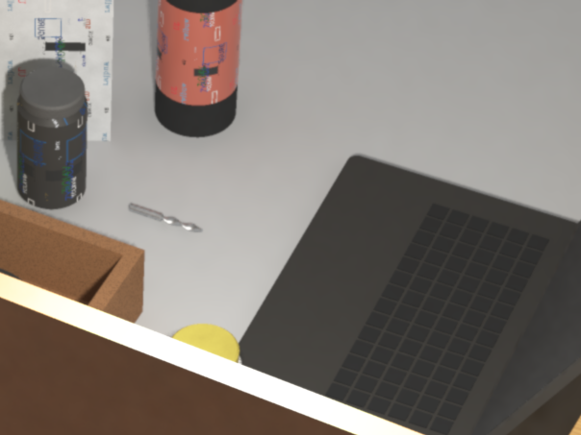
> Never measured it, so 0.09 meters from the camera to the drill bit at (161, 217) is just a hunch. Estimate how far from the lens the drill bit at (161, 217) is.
about 3.33 meters
